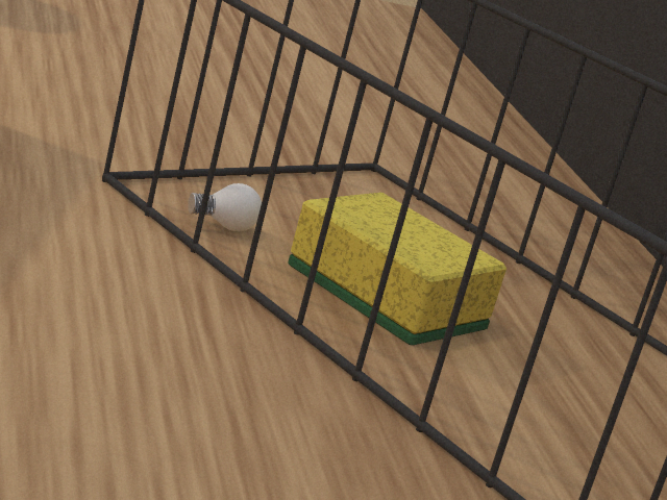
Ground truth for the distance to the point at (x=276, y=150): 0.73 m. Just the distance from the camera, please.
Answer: 0.73 m
